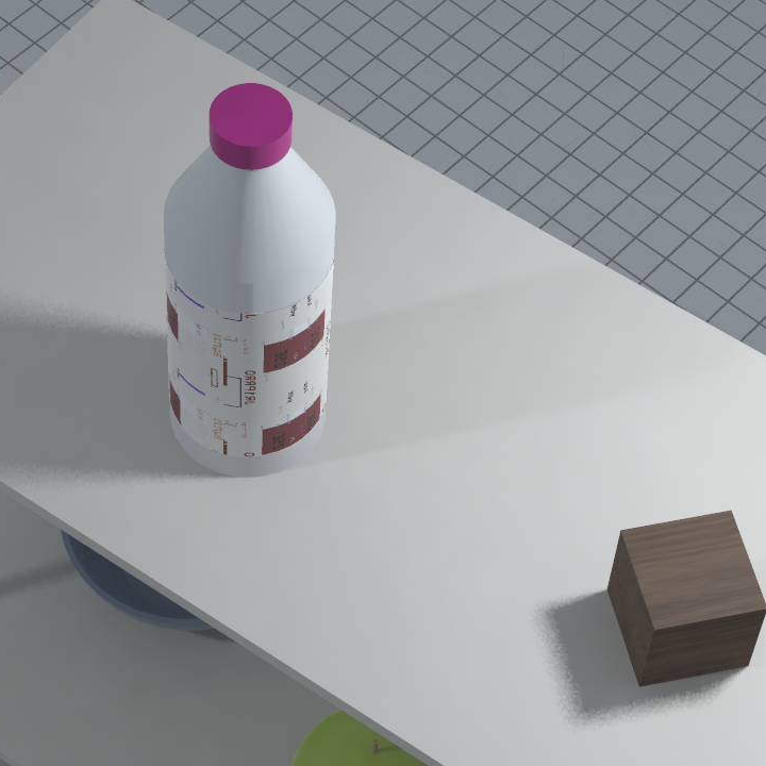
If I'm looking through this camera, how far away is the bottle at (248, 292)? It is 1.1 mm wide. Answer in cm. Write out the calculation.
1.1 mm can't be right, so I'll go by the picture.
Actual span ~ 6.3 cm
Opposite edges: (165, 280), (332, 280)
Span in the image = 332 - 165 = 167 px
Focal length ~ 2630 px
Depth = focal length * actual span / span in the image = 2630 * 6.3 / 167 = 99.2 cm
